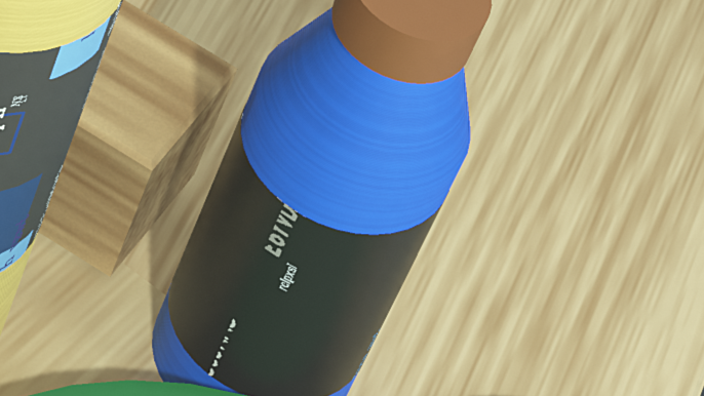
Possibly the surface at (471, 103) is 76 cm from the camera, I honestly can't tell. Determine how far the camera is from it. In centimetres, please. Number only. 83.1
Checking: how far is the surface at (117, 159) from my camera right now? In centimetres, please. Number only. 73.2
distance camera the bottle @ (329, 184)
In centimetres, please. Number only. 67.6
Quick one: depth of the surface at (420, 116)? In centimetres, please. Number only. 67.2
